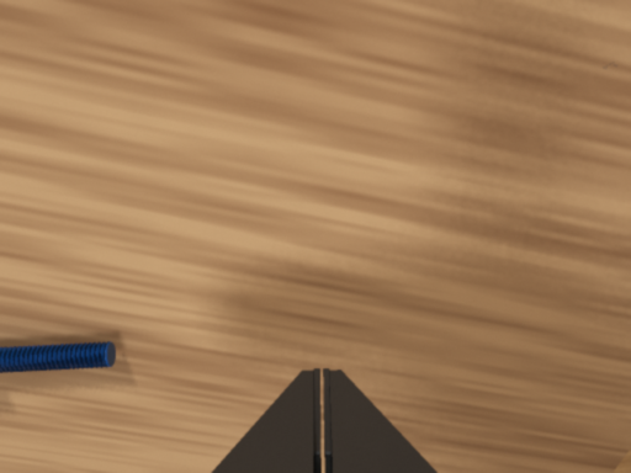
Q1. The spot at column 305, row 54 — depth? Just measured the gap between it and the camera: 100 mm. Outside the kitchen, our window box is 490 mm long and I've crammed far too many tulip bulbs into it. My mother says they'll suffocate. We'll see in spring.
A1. 100 mm

